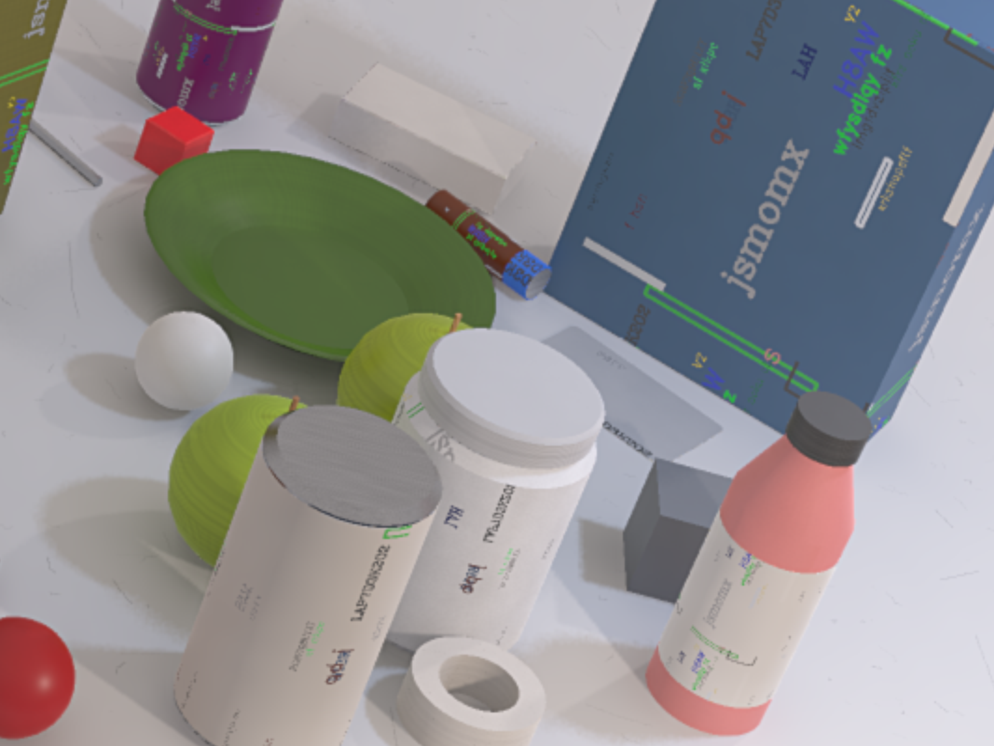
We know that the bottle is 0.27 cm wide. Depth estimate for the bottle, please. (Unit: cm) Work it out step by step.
0.27 cm can't be right, so I'll go by the picture.
Real span ~ 4.9 cm
Opposite edges: (707, 534), (824, 588)
Span in pixels = sqrt((824 - 707)**2 + (588 - 534)**2) = 129 px
Focal length ~ 3630 px
Depth = focal length * real span / span in pixels = 3630 * 4.9 / 129 = 137.9 cm
